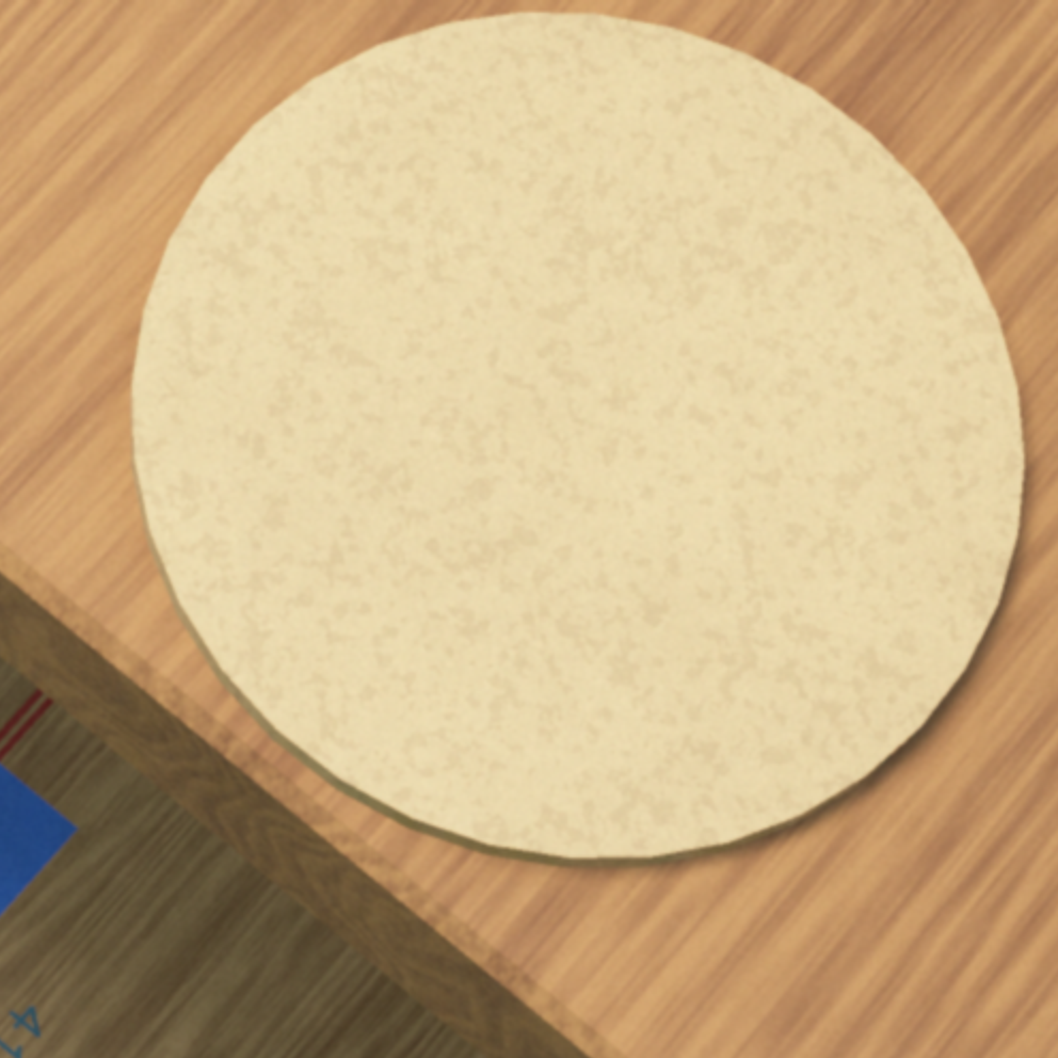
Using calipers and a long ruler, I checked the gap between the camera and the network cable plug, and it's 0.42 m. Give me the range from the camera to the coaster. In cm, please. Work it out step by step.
Real size ≈ 9.5 cm
Endpoints: (150, 298), (1000, 582)
Size in the image = √((1000 − 150)² + (582 − 298)²) = 896 px
Focal length ≈ 4340 px
Depth = focal length × real size ÷ size in the image = 4340 × 9.5 ÷ 896 = 46.0 cm
